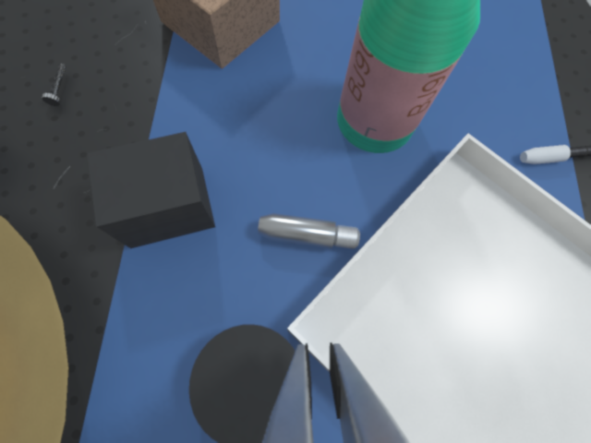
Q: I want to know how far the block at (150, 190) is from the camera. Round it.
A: 0.17 m
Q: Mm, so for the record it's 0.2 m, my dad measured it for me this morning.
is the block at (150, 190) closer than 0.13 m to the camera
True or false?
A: False
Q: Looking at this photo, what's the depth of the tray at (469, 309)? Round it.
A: 0.23 m
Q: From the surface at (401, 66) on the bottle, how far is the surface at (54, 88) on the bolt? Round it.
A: 0.24 m
